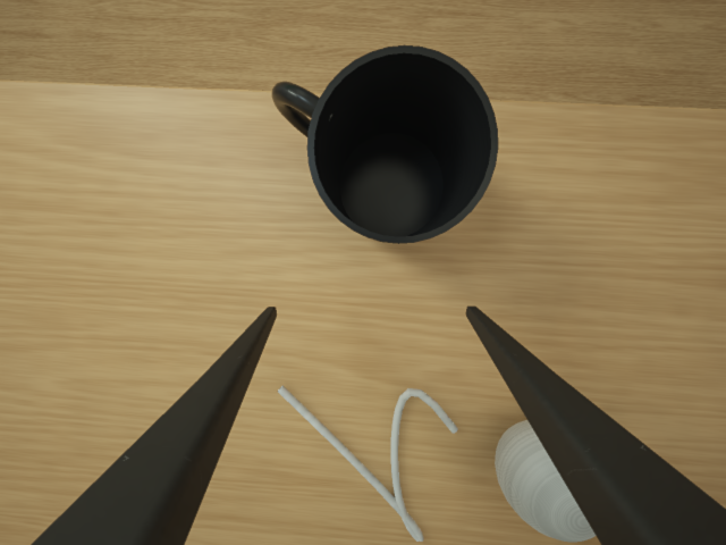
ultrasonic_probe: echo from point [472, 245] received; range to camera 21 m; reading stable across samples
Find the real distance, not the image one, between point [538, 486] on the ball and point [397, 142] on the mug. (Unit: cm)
23.6 cm or so.
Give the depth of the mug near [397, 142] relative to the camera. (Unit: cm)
About 20.5 cm.
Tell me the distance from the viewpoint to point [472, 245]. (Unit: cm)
I think there's been a mix-up: it looks like 21.4 cm, not 21 m.
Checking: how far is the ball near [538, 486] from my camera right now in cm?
It's 17.2 cm away.
